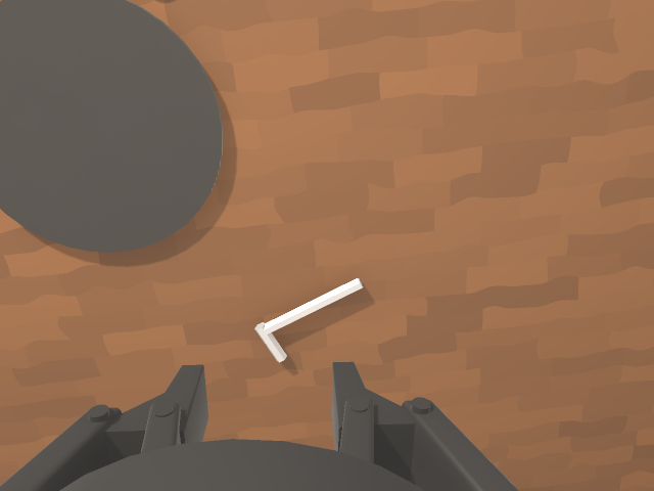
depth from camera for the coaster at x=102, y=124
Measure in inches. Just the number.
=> 7.7
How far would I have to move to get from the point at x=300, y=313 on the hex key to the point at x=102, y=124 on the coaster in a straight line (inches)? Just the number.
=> 4.5
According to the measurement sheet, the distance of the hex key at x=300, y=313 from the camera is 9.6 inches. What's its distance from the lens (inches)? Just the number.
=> 9.6
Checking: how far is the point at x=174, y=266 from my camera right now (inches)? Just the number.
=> 9.3
